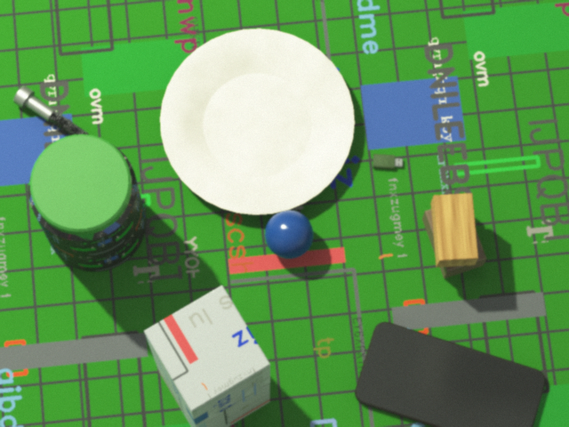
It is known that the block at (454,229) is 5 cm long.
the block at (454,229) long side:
5 cm
